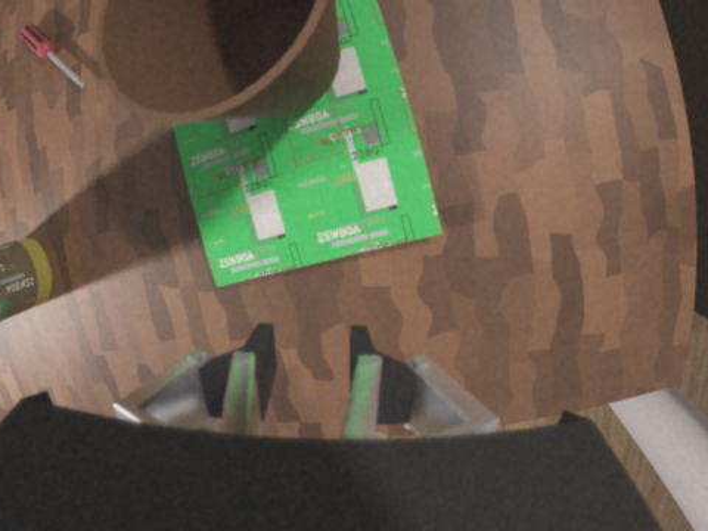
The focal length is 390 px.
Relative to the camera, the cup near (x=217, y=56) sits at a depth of 16.8 cm.
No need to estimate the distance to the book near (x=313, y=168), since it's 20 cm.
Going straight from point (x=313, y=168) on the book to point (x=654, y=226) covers 20.4 cm.
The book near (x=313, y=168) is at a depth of 20 cm.
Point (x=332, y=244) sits 20.7 cm from the camera.
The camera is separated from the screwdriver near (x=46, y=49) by 20.7 cm.
